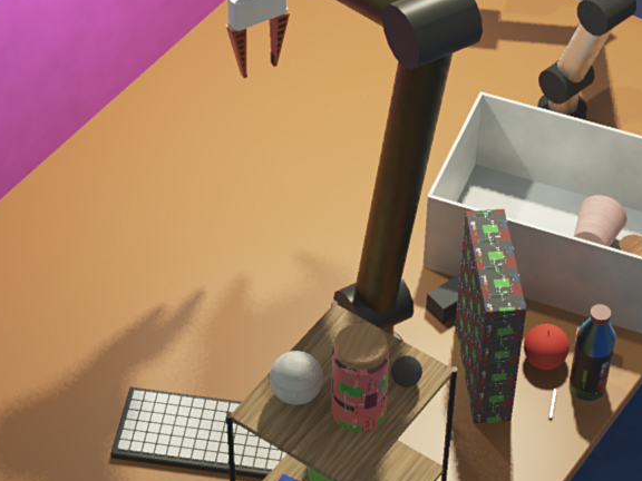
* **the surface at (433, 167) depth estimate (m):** 3.22
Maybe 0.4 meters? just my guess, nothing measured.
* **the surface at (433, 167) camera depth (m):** 3.22
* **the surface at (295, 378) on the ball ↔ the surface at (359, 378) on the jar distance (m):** 0.1
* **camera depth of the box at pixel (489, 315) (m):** 2.66
